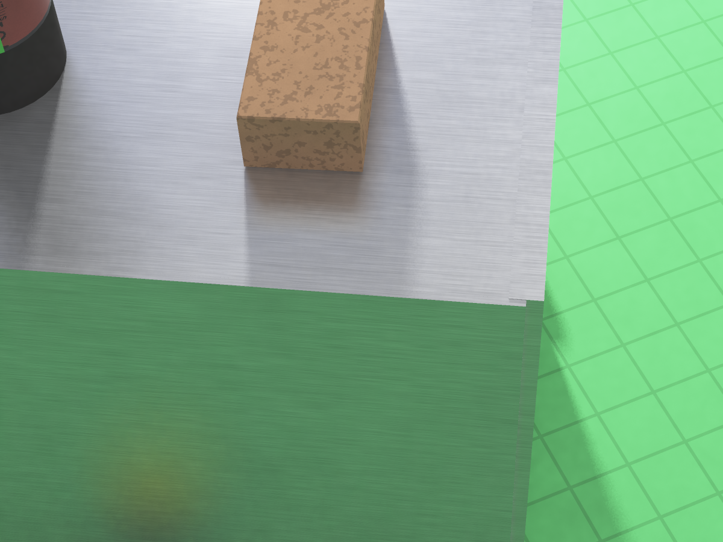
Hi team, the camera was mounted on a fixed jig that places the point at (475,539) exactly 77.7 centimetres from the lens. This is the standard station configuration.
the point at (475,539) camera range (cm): 77.7
